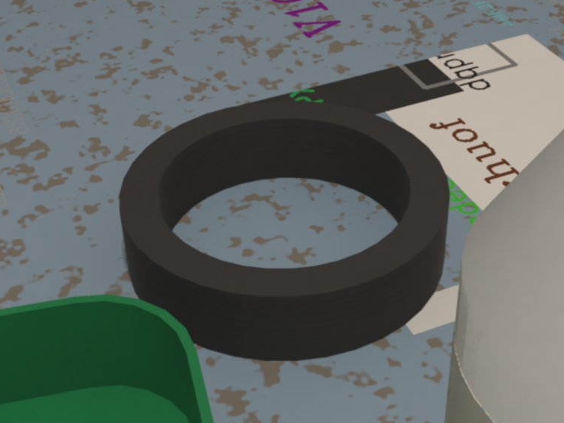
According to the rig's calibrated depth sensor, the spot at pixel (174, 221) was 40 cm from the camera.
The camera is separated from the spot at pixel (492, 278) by 17.6 cm.
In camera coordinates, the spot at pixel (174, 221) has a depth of 40 cm.
